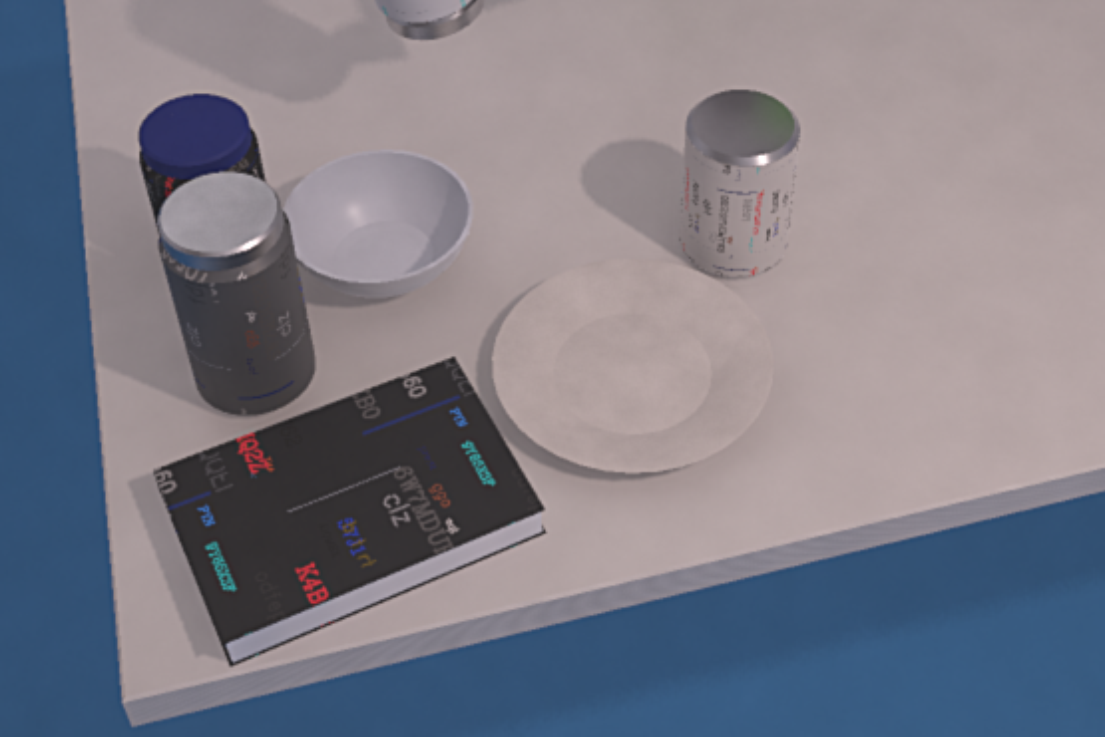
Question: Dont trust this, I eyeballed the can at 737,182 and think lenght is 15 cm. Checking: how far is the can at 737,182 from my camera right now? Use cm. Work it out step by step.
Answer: Actual span ~ 12.5 cm
Endpoints: (734, 276), (744, 89)
Span in the image = sqrt((744 - 734)**2 + (276 - 89)**2) = 187 px
Focal length ~ 1650 px
Distance = focal length * actual span / span in the image = 1650 * 12.5 / 187 = 110.3 cm
